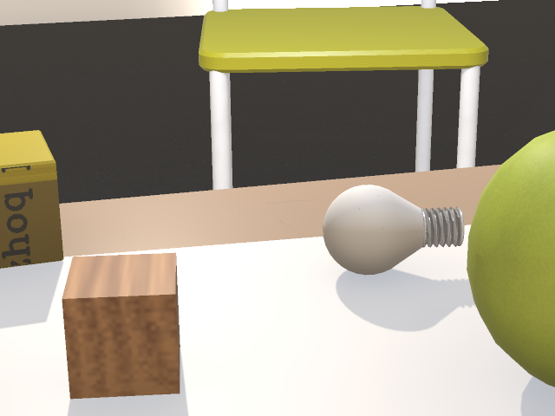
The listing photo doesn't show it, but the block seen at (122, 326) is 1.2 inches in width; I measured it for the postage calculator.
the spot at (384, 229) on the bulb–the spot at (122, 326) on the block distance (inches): 4.2
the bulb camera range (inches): 14.2
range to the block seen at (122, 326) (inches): 11.5
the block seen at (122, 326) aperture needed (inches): 1.2
